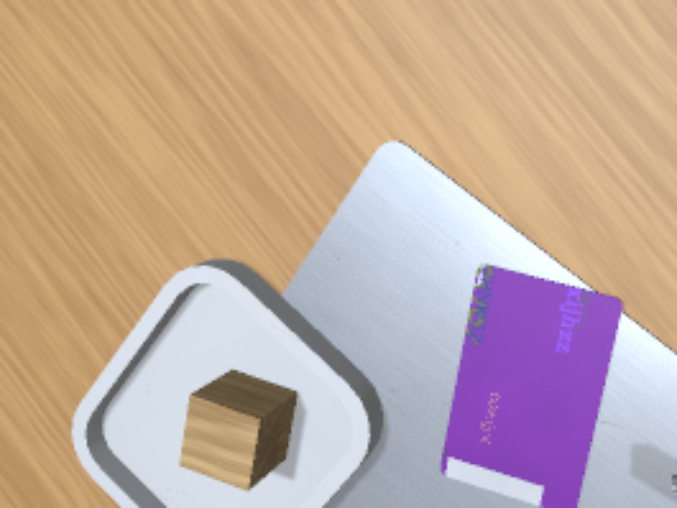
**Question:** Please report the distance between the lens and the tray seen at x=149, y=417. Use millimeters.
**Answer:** Around 406 mm.

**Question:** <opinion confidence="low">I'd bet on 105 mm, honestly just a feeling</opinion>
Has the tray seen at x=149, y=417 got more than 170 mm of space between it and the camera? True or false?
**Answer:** True.

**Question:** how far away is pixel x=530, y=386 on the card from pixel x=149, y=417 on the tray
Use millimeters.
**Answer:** Around 166 mm.

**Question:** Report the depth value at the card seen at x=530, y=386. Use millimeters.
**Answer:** Around 334 mm.

